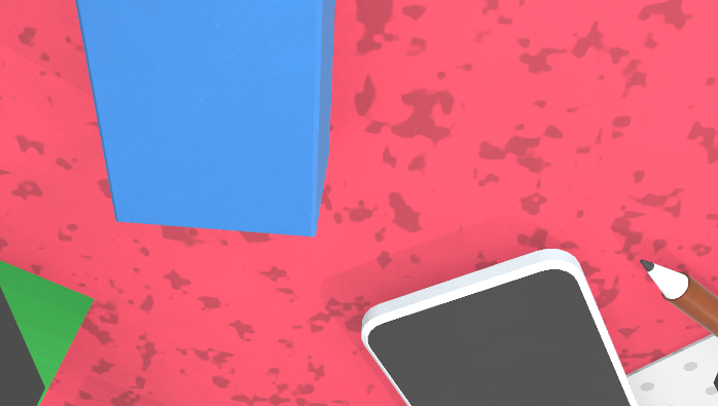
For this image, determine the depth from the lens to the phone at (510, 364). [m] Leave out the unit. 0.214
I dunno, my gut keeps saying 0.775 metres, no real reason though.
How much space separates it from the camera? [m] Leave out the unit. 0.214
